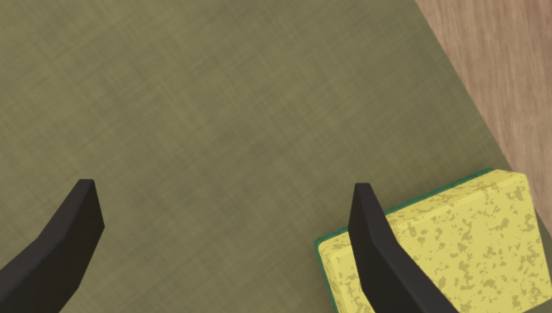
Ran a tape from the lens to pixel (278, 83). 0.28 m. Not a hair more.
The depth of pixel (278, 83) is 0.28 m.
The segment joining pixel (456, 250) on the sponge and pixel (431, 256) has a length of 0.018 m.
